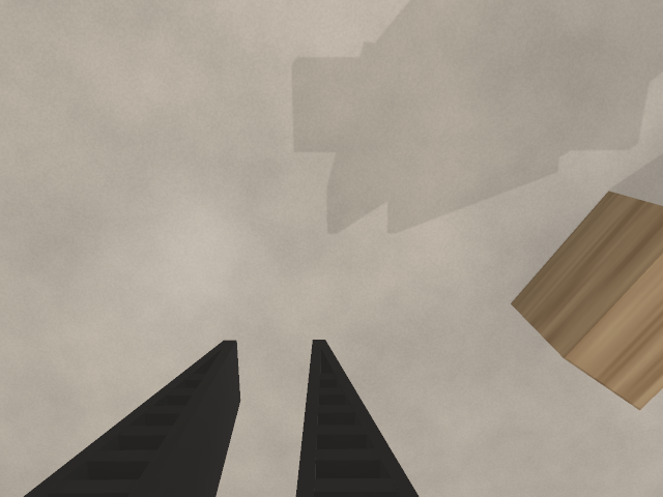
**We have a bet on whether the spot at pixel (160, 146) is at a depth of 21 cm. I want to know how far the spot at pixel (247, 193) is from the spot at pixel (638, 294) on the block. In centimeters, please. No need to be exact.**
12

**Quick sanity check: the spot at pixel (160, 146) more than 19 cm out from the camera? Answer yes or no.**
No.

